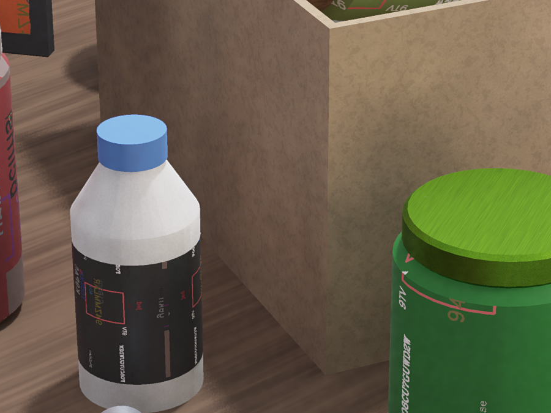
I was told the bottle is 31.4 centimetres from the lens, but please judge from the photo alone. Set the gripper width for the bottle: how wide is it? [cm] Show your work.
Depth ~ 91.5 cm
Edges: (72, 265), (201, 262)
Apparent span = sqrt((201 - 72)**2 + (265 - 262)**2) = 129 px
Focal length ~ 2090 px
Real span = depth * apparent span / focal length = 91.5 * 129 / 2090 = 5.6 cm
